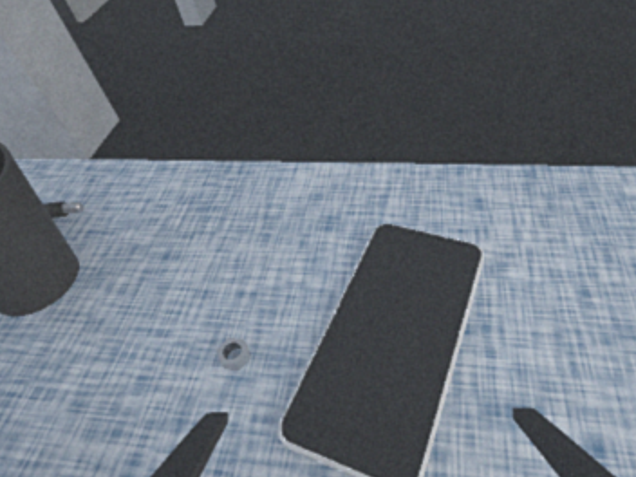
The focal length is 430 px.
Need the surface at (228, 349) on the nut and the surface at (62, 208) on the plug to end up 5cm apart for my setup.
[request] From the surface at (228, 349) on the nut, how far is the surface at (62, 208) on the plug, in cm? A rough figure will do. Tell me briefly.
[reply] 20cm
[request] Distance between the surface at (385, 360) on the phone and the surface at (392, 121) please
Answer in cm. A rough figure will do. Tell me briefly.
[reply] Somewhere around 160cm.
